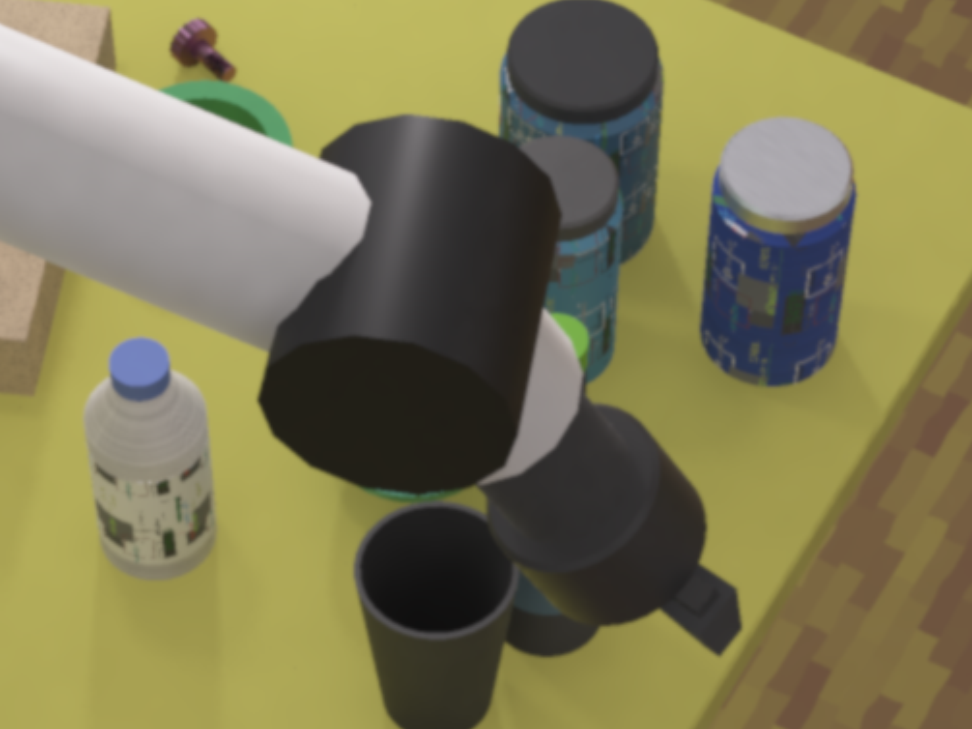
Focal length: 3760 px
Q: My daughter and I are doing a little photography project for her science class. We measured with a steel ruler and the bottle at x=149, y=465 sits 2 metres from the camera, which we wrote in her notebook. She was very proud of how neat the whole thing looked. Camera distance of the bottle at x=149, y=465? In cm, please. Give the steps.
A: Distance from the camera ~ 200.0 cm, as given
No estimate is needed, so the answer is 200.0 cm.
